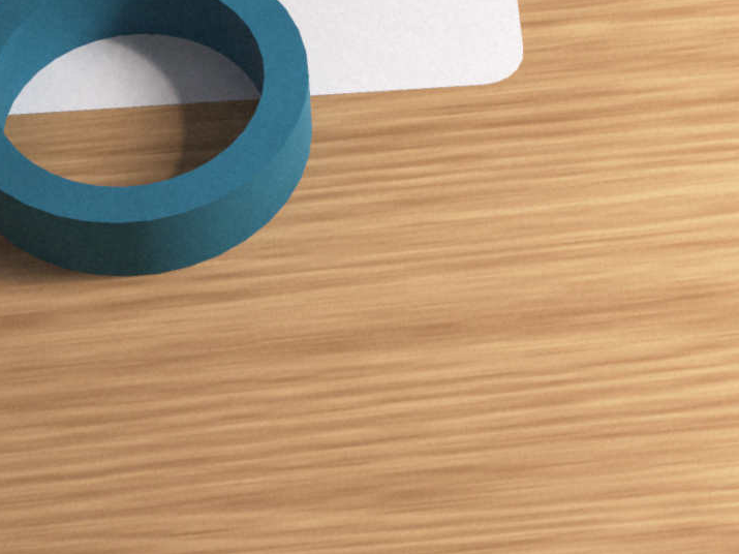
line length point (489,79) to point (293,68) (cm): 6
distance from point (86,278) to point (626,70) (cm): 17
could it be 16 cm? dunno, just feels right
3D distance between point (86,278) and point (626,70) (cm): 17
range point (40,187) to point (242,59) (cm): 8
